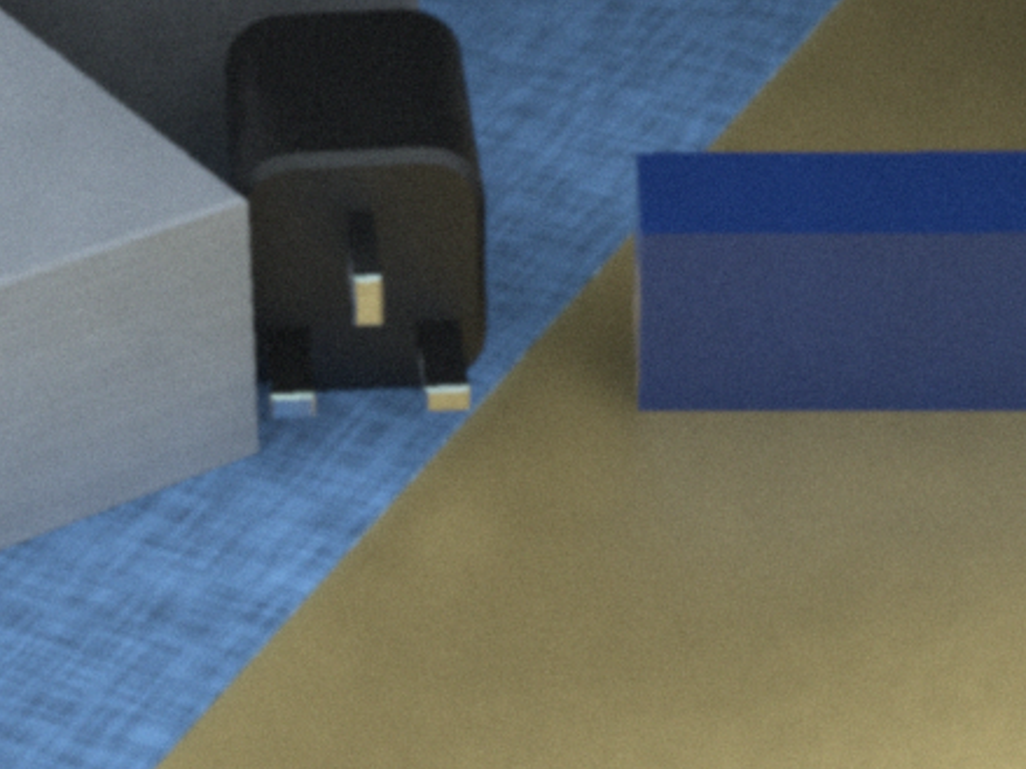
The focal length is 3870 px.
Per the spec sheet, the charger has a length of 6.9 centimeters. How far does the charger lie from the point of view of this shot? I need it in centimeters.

65.5

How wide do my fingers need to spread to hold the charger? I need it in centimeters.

4

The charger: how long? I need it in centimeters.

6.9

